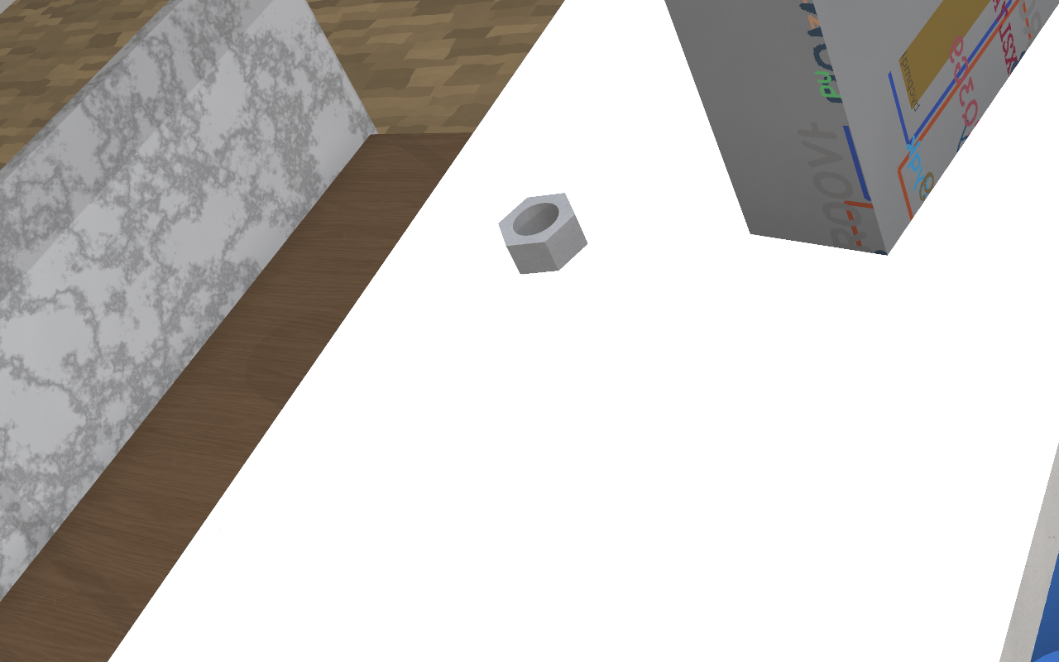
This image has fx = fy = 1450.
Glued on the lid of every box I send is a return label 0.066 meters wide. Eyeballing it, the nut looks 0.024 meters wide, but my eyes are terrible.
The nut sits 0.368 meters from the camera.
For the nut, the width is 0.019 meters.
